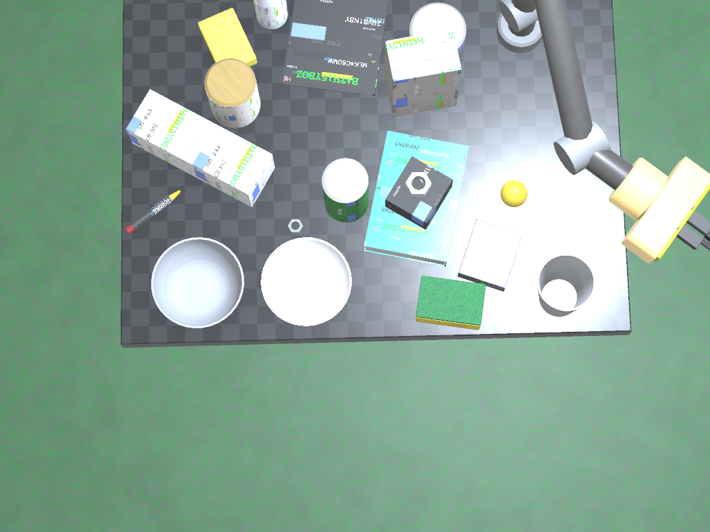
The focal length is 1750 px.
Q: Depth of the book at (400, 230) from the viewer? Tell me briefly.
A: It's about 8.4 ft away.
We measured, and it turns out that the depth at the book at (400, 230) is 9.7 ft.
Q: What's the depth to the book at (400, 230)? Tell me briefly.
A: 9.7 ft.
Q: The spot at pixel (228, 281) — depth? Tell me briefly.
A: The depth is 9.7 ft.
